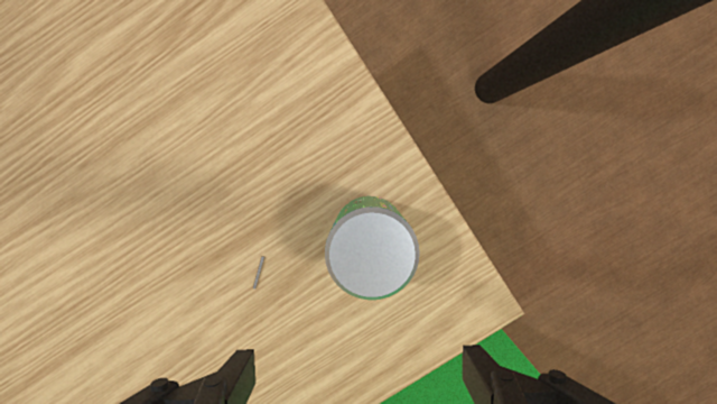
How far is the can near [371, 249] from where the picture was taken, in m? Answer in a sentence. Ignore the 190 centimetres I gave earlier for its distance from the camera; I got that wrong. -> The can near [371, 249] sits 0.284 m from the camera.
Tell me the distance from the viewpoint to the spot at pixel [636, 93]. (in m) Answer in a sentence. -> The spot at pixel [636, 93] sits 1.072 m from the camera.
